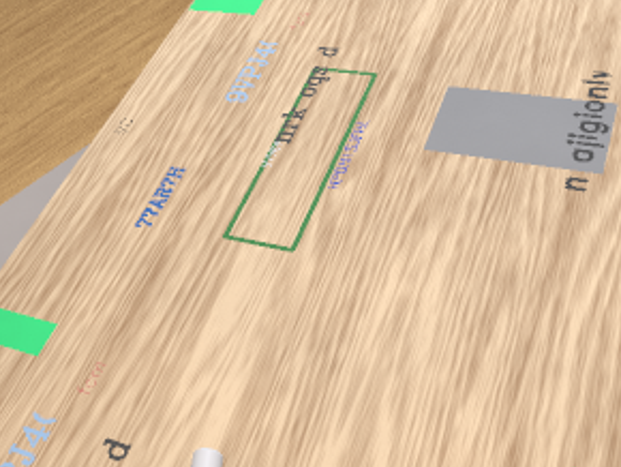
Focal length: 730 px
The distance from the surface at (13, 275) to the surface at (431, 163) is 17.7 cm.
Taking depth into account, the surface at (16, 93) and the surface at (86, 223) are 126.8 cm apart.
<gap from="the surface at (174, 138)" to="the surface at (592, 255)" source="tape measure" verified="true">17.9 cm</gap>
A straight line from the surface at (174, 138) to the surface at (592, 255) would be 17.9 cm long.
